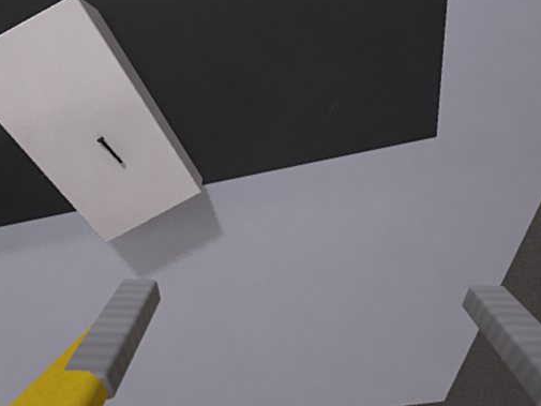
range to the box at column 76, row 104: 20 cm.
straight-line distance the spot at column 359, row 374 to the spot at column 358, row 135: 34 cm.
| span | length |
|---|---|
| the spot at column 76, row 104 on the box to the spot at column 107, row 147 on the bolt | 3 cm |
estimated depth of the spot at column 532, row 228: 136 cm.
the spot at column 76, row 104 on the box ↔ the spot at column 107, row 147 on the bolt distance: 3 cm.
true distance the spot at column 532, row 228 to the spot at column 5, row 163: 181 cm.
